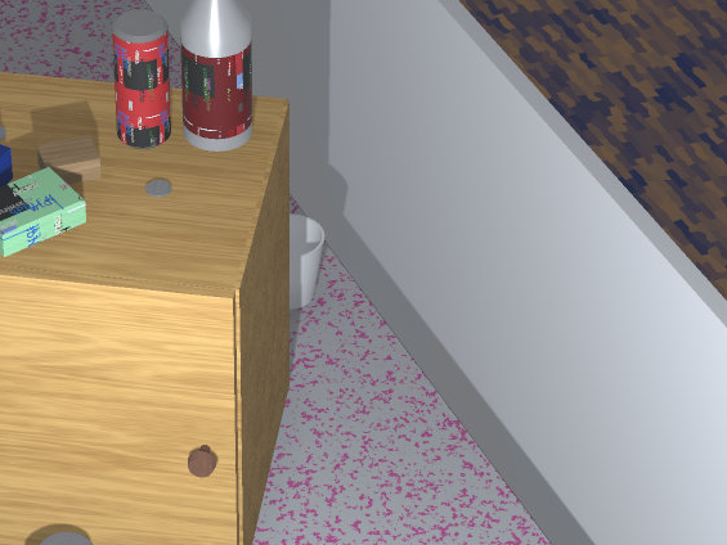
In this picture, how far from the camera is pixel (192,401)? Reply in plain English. I'd estimate 2.74 metres.
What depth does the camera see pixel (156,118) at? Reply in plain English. Looks like 2.81 metres.
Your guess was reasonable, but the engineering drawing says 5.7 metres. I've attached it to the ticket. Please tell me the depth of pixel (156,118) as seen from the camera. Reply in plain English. It's 5.7 metres away.
